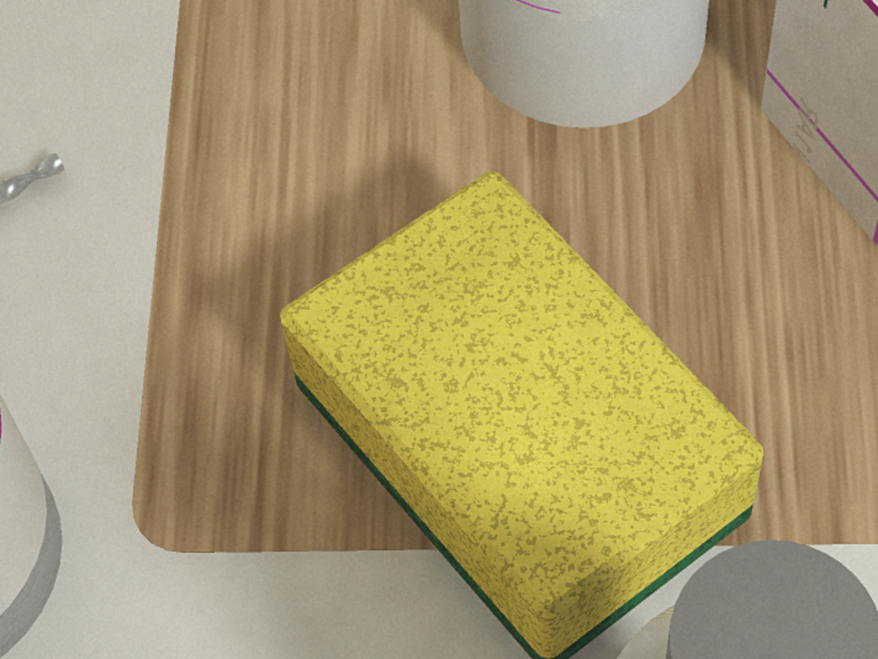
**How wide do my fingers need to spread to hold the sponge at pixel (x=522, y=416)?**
2.5 inches

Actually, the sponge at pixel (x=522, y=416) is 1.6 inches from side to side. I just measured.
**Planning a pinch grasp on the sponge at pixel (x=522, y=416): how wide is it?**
1.6 inches

